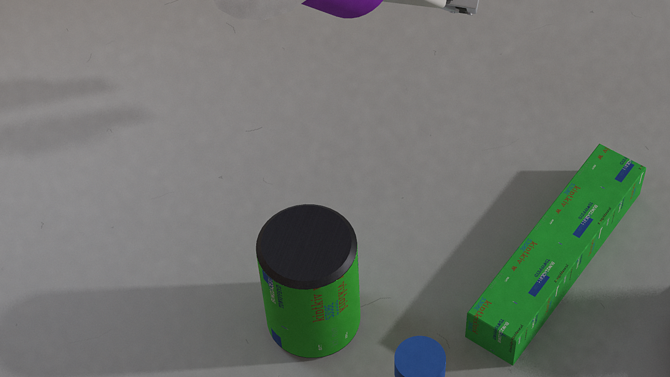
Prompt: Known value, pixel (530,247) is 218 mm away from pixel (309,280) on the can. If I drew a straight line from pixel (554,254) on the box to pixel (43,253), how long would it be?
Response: roughly 463 mm

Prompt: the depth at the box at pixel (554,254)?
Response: roughly 1152 mm

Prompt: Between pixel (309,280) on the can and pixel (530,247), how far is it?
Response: 218 mm

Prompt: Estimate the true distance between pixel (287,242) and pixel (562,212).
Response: roughly 261 mm

